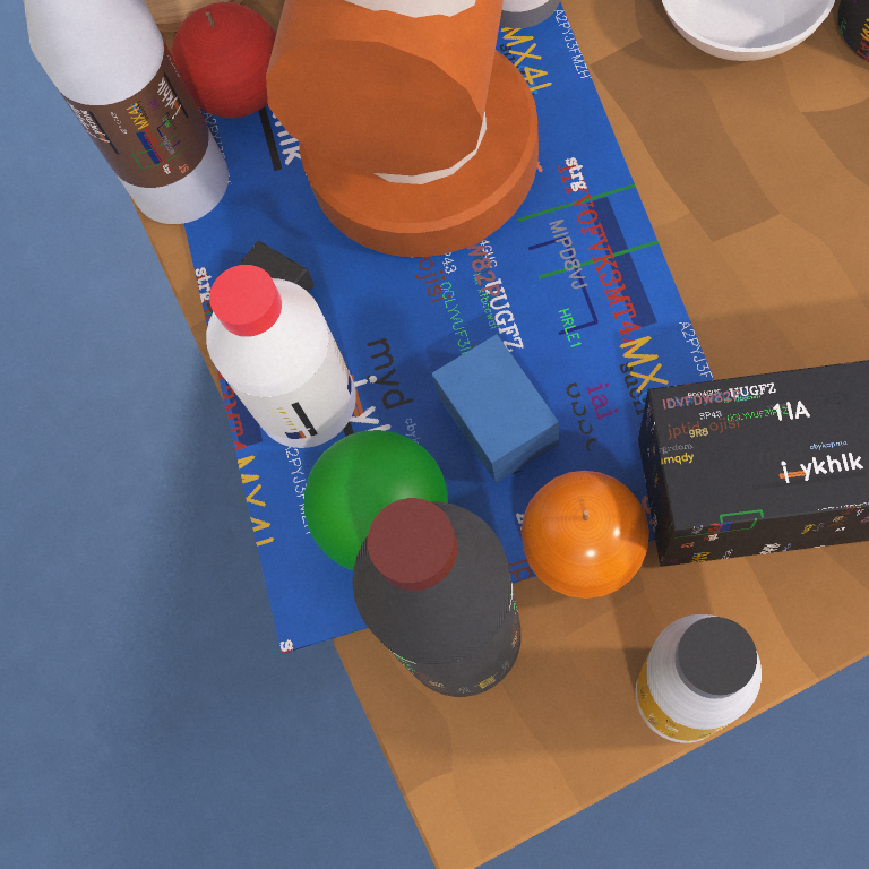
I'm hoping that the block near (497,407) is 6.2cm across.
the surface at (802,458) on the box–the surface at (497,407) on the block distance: 15.4cm
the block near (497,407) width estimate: 4.3cm
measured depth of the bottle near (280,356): 50.8cm
